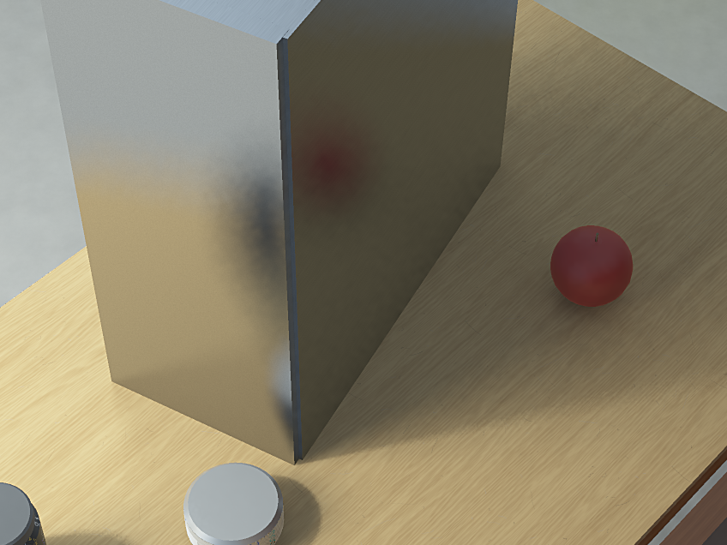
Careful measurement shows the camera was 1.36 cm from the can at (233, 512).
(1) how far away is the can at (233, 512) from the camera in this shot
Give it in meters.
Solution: Roughly 1.36 metres. The 1.36 cm figure must have the wrong number or unit.
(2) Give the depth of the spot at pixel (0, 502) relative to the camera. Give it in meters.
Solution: 1.28 metres
